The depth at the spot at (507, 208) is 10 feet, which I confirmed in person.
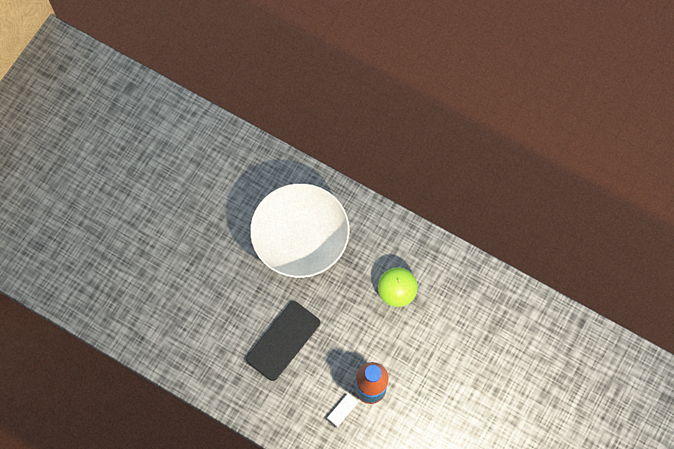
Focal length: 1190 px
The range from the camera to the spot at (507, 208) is 10 feet.
